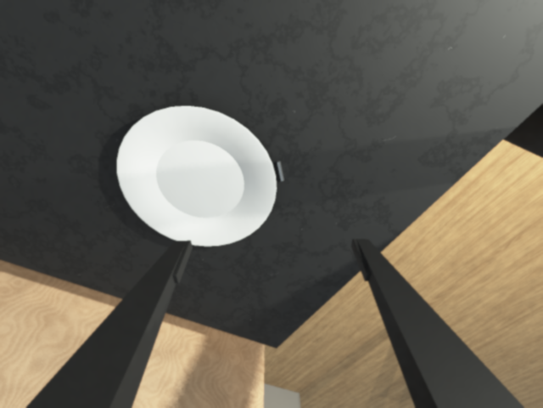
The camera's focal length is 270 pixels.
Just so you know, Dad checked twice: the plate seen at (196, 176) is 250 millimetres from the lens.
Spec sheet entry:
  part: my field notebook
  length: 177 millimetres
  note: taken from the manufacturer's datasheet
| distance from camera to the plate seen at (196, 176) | 250 millimetres |
